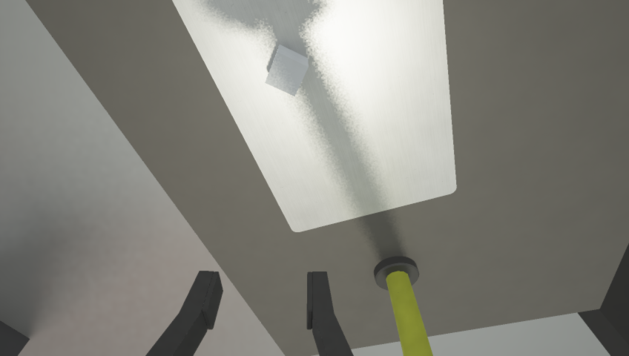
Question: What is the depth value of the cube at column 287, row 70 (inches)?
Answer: 14.2

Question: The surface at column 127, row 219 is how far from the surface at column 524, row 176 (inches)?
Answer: 69.3

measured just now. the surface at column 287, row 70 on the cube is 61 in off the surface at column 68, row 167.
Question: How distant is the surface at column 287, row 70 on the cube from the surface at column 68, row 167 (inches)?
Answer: 61

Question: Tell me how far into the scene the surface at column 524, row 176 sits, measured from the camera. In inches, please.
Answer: 19.9

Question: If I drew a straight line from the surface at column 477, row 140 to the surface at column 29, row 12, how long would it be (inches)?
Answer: 57.9

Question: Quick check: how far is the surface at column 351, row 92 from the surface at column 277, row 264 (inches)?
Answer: 14.9

